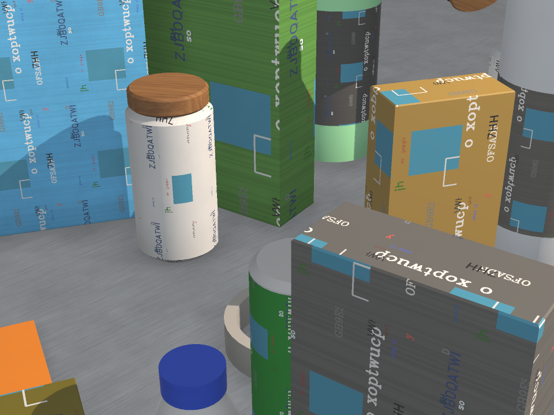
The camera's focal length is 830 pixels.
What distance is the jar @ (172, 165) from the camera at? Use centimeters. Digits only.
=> 63.3
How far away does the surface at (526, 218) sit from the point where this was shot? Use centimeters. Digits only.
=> 63.2
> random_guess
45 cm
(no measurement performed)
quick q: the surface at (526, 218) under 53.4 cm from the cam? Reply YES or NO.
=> NO
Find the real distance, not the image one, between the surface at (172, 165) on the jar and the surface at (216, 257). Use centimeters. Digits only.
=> 9.5
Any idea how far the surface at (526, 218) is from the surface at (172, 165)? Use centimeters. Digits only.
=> 27.2
